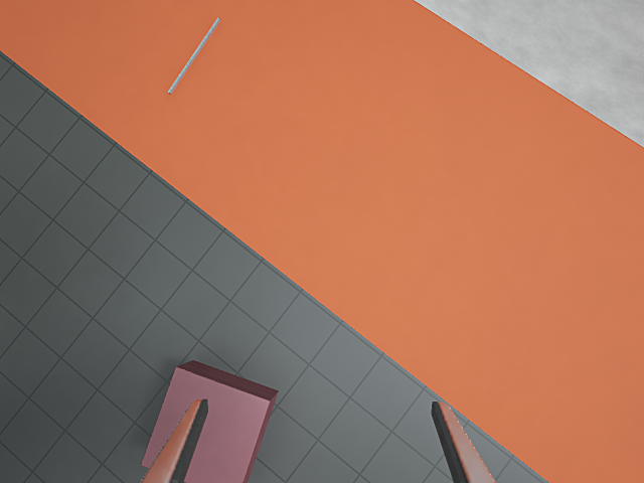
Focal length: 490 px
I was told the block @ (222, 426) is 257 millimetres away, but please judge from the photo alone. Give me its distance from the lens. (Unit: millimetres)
277
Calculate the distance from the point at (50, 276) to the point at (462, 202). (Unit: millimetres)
275
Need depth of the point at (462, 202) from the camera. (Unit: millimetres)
316
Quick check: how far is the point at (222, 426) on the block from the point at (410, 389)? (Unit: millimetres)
114
